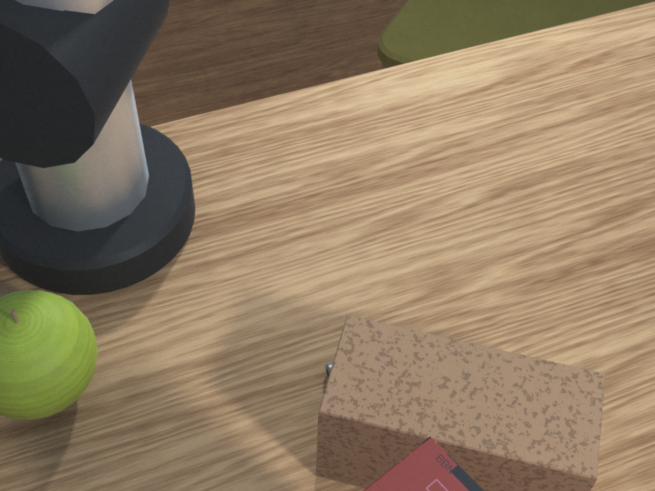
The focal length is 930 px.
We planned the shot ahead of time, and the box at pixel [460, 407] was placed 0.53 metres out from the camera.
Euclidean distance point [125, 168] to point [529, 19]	1.073 metres
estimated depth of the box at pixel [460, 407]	0.53 metres
